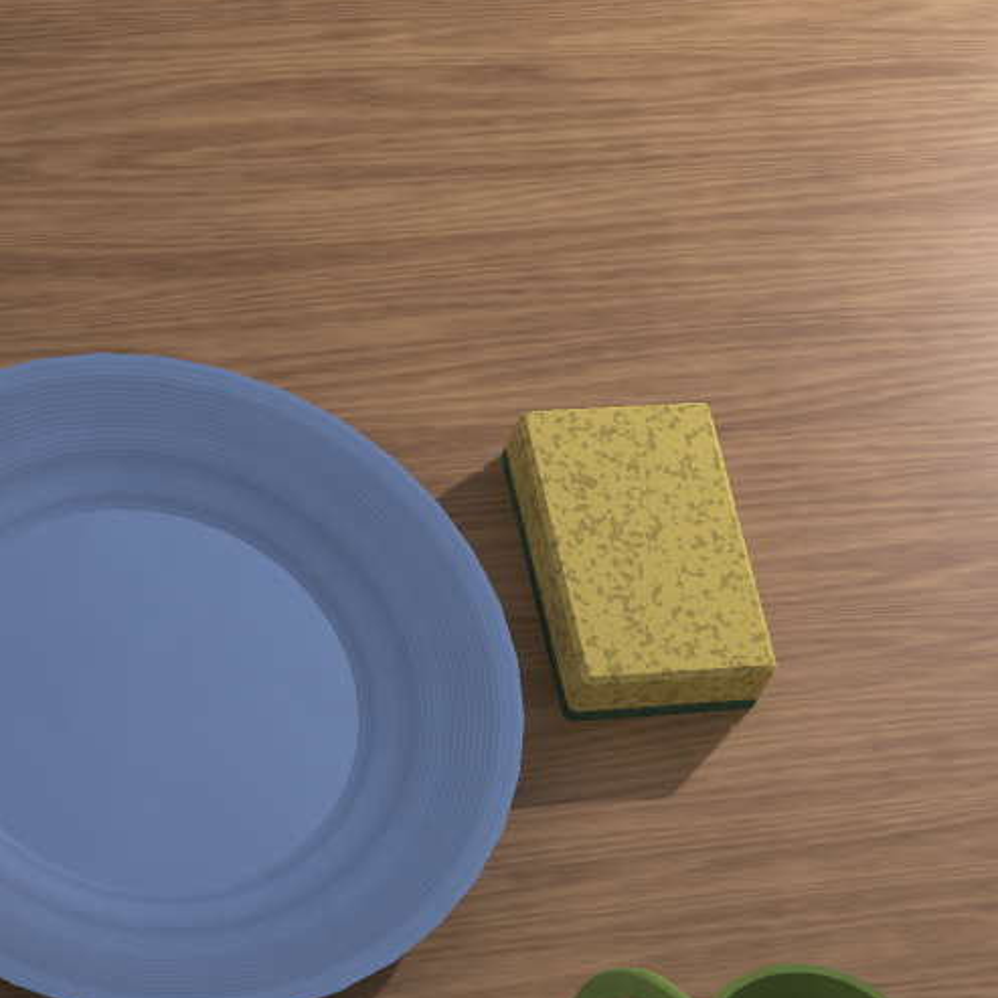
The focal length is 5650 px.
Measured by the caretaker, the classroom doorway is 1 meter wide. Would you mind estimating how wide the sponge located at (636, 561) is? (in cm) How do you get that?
Distance from the camera ≈ 187.0 cm
Edges: (533, 585), (741, 535)
Apparent size = √((741 − 533)² + (585 − 535)²) = 214 px
Actual size = distance from the camera × apparent size / focal length = 187.0 × 214 / 5650 = 7.1 cm
